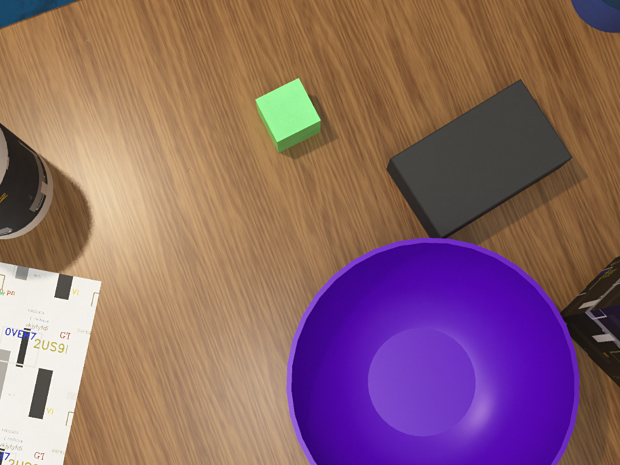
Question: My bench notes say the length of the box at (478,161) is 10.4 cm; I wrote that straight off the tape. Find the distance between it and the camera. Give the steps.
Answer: Actual size = 10.4 cm (given)
Edge pixels: (408, 204), (546, 119)
Apparent size = √((546 − 408)² + (204 − 119)²) = 162 px
Focal length ≈ 990 px
Depth = focal length × actual size / apparent size = 990 × 10.4 / 162 = 63.6 cm
